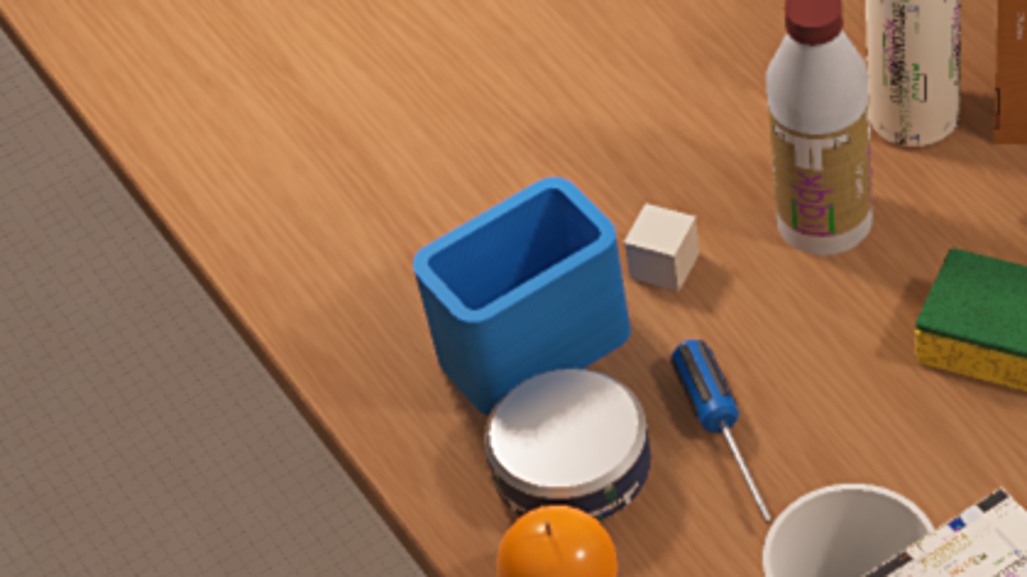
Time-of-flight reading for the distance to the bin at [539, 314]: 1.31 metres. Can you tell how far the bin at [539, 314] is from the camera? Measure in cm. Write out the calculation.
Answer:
Distance ≈ 131.0 cm (from the question)
No estimate is needed, so the answer is 131.0 cm.
